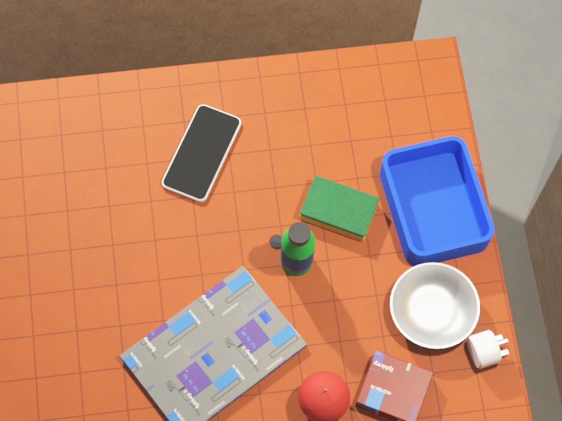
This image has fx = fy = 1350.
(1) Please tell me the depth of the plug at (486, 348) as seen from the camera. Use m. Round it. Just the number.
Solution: 1.8
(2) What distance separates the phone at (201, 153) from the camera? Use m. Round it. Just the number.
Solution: 2
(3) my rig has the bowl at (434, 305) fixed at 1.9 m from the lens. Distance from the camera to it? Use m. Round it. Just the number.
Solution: 1.9
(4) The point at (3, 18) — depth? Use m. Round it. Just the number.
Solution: 2.2
